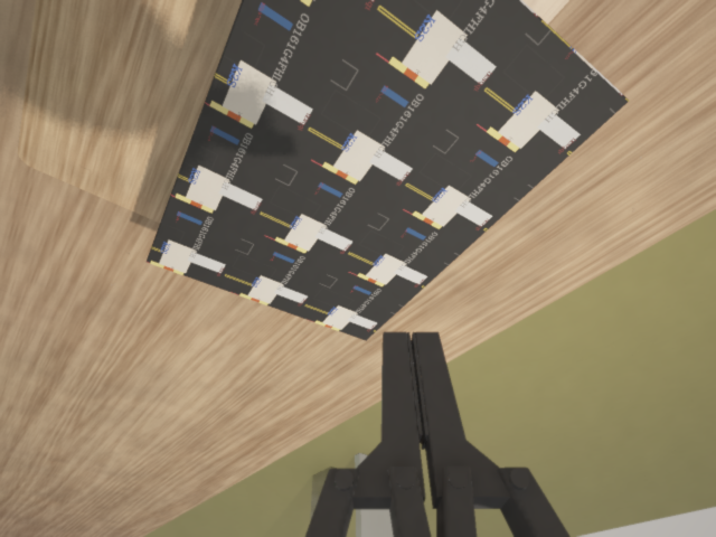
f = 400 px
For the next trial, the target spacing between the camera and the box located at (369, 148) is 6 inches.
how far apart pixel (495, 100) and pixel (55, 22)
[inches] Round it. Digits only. 8
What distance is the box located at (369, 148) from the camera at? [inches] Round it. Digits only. 8
